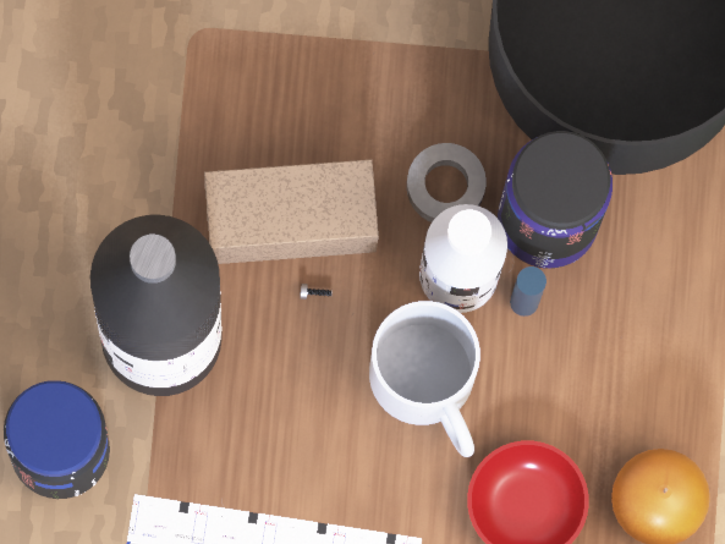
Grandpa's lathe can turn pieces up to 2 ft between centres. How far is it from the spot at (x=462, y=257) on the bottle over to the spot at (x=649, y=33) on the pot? Going straight from the spot at (x=462, y=257) on the bottle to the spot at (x=649, y=33) on the pot covers 0.9 ft.
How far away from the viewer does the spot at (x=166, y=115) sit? Along the camera's viewing axis, the spot at (x=166, y=115) is 10.8 ft out.
